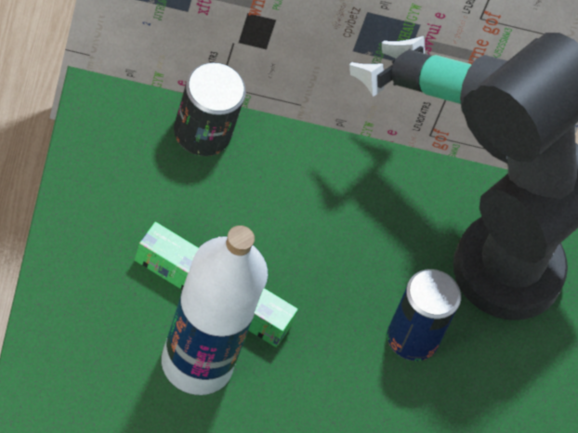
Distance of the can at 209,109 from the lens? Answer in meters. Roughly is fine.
3.8 m
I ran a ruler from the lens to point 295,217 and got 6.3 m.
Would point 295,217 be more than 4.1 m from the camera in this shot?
yes
